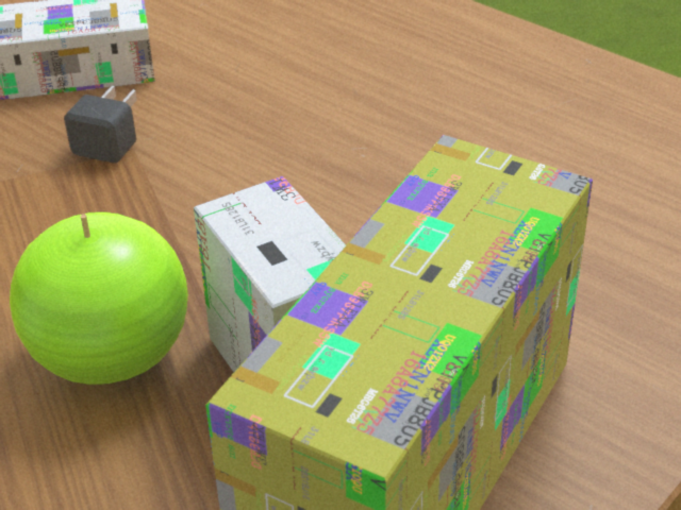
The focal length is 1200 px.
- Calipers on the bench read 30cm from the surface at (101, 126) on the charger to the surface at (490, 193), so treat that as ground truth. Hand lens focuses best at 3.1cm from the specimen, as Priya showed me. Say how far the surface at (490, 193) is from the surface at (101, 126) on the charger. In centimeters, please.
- That's given as 30cm.
